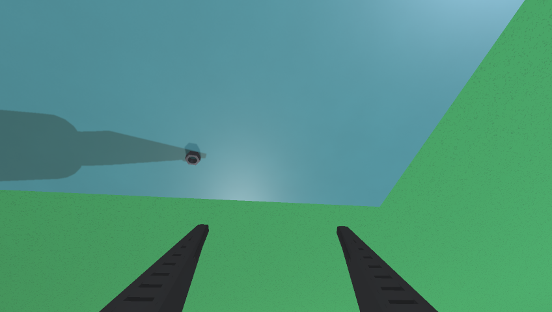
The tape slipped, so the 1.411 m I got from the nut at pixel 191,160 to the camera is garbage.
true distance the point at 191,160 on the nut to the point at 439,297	0.544 m
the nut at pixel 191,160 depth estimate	0.186 m
